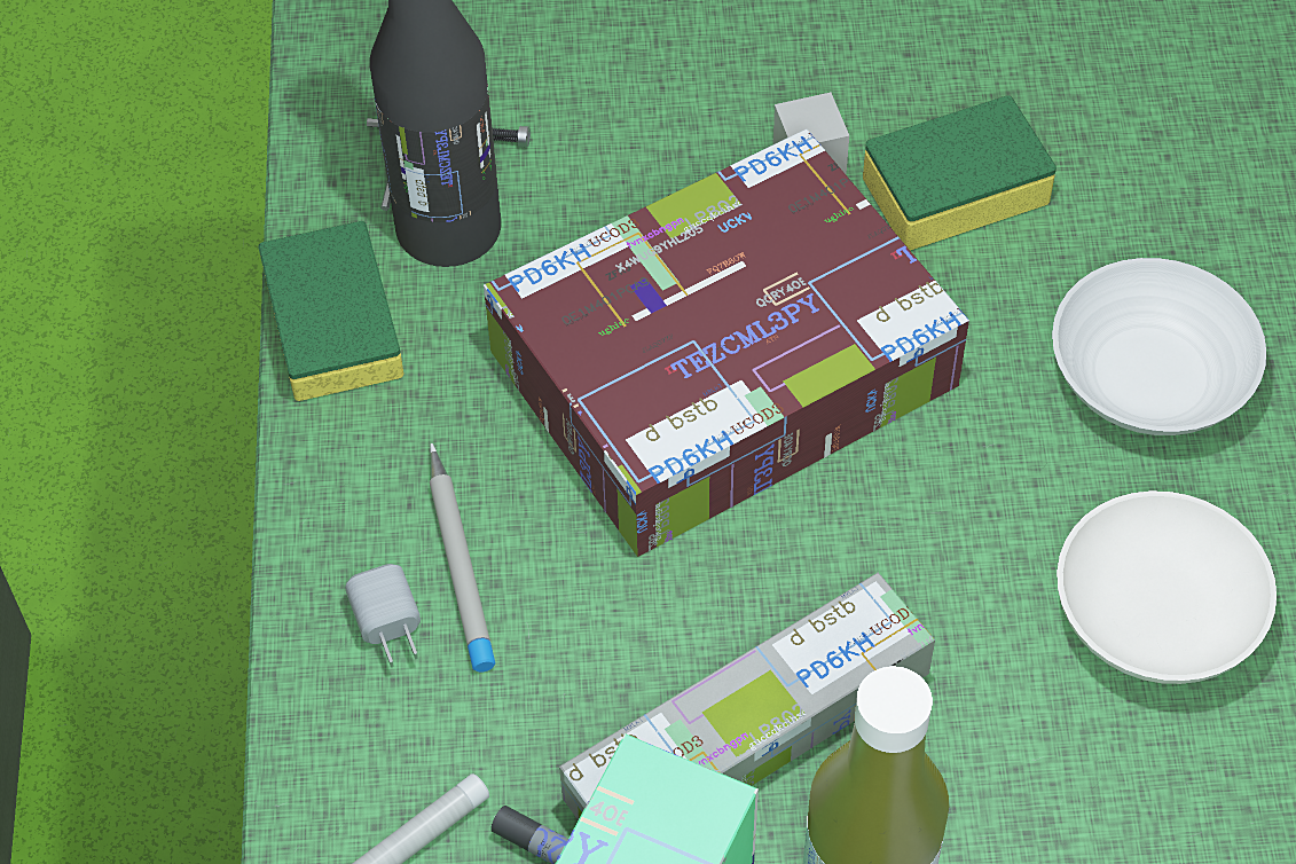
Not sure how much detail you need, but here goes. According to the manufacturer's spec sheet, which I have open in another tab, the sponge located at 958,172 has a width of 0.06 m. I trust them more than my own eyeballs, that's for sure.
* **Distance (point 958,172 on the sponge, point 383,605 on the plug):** 0.37 m
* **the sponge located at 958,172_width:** 0.06 m
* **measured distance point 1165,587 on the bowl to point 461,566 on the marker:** 0.32 m
